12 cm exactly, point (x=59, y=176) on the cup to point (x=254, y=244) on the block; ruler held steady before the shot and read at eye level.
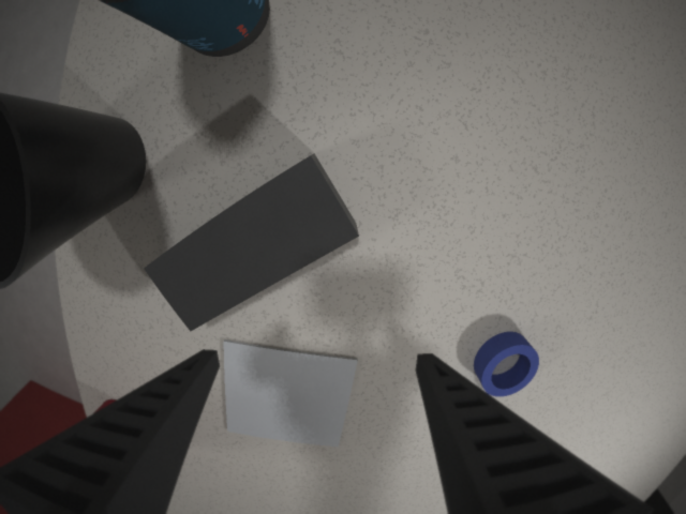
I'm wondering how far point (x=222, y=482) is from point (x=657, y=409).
Approximately 59.6 cm.
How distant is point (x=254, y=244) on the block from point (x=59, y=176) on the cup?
12 cm.
